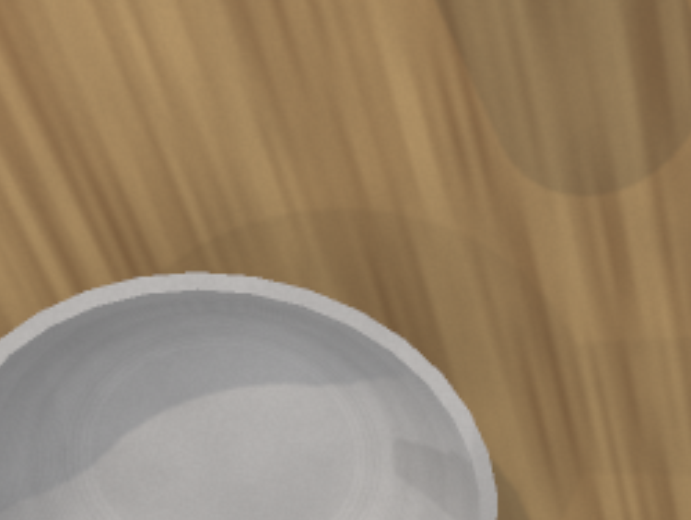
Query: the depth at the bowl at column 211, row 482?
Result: 6.4 inches.
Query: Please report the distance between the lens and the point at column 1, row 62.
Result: 5.2 inches.
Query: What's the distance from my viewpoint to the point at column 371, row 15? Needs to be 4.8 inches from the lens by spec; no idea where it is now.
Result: 5.2 inches.
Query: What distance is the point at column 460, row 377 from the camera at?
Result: 6.3 inches.
